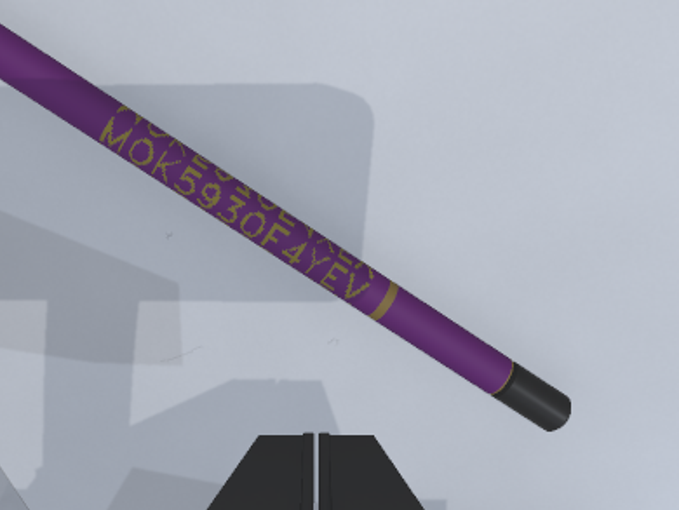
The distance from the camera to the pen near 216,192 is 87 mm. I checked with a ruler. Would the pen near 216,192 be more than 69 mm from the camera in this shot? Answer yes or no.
Yes

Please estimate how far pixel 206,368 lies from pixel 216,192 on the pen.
It comes to 28 mm.

